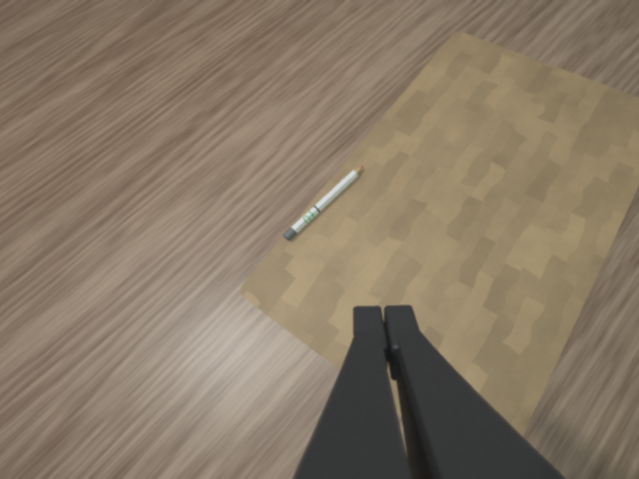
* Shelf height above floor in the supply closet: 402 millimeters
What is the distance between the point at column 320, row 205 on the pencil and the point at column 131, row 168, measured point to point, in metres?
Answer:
0.222
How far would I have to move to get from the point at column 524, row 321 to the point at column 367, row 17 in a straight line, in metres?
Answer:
0.419
